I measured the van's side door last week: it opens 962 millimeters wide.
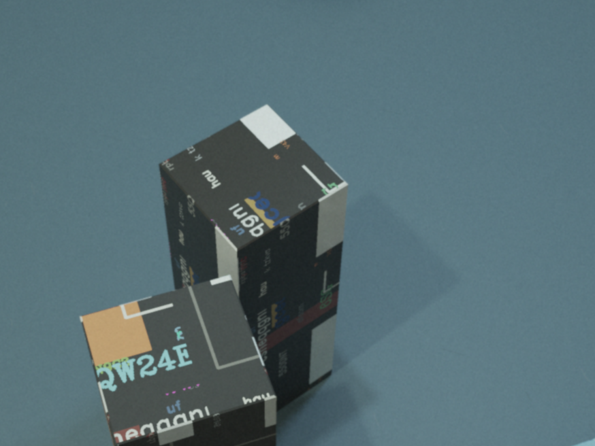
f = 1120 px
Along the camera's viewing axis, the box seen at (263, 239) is 546 millimeters out.
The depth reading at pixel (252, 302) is 583 millimeters.
